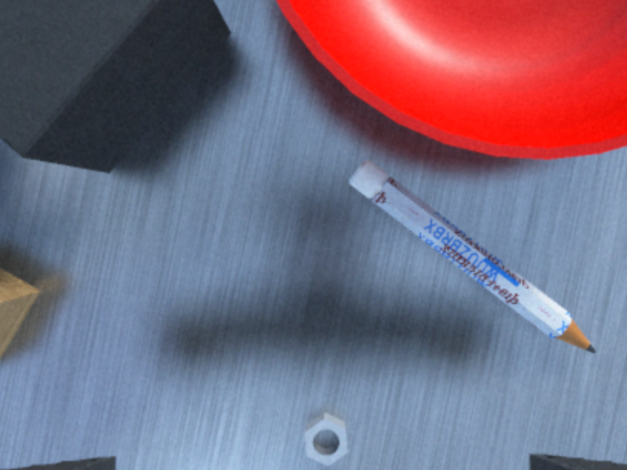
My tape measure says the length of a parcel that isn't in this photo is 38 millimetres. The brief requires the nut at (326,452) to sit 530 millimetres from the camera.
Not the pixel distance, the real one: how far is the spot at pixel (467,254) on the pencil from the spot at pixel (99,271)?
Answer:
117 millimetres.
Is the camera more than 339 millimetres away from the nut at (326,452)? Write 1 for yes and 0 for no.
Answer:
0
